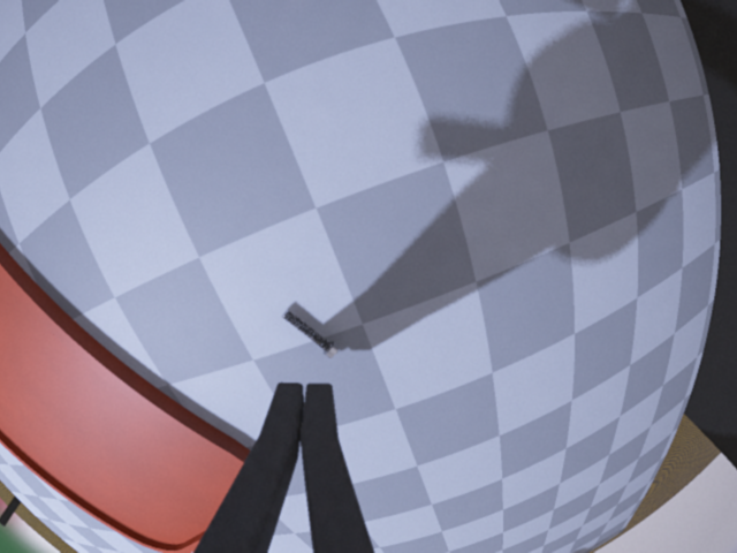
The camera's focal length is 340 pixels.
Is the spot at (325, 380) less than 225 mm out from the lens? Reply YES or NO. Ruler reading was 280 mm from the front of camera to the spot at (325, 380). NO.
